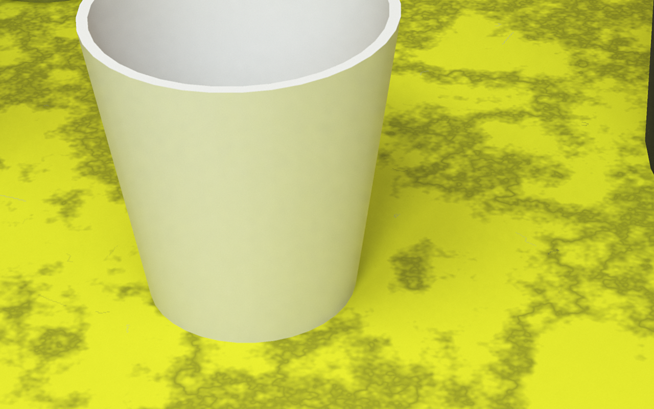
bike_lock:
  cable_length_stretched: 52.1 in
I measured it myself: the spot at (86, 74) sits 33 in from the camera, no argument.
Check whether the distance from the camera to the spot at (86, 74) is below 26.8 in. No
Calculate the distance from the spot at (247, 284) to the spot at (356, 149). 2.5 in
